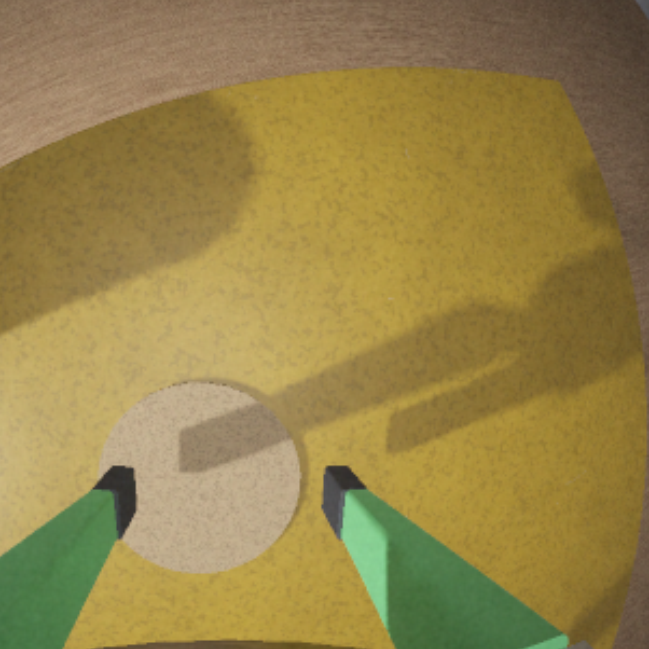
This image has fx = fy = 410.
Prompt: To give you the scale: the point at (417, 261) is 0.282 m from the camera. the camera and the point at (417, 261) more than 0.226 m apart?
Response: Yes.

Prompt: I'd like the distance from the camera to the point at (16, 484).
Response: 0.191 m.

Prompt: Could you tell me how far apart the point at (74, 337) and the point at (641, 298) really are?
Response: 2.983 m.

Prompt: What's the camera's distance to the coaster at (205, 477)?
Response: 0.225 m.

